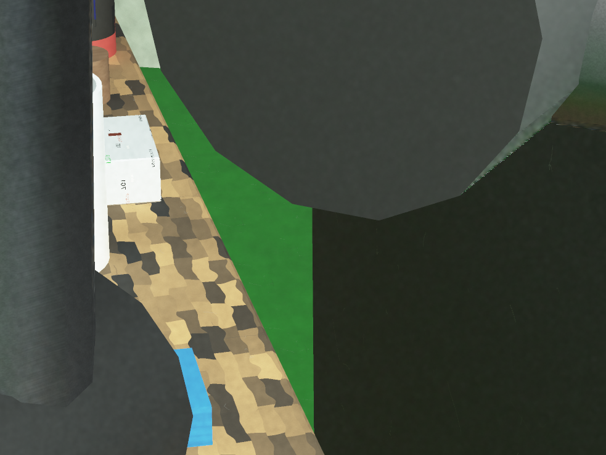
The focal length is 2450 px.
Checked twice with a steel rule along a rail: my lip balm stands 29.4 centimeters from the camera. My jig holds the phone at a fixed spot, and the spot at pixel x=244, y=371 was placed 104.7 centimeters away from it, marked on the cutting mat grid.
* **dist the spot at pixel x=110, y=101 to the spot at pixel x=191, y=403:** 39.9 centimeters
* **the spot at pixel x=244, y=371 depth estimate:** 104.7 centimeters
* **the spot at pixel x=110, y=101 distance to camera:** 135.1 centimeters
